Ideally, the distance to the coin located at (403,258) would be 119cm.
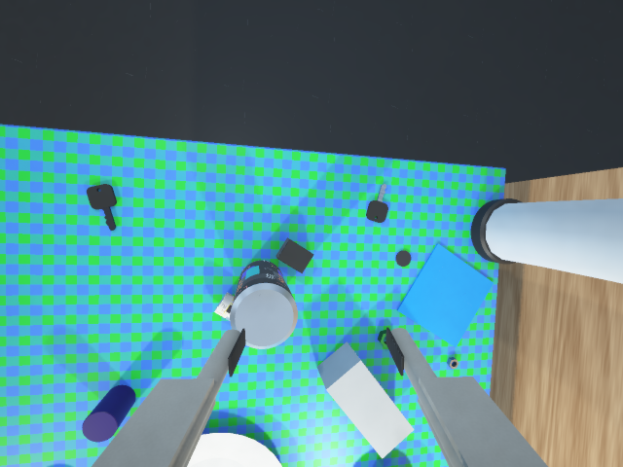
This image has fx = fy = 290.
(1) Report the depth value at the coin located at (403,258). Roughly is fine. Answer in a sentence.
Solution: The distance from the camera to the coin located at (403,258) is 39cm.
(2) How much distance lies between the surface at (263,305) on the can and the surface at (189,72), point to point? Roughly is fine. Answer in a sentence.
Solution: Measured point to point, the surface at (263,305) on the can and the surface at (189,72) are 127cm apart.
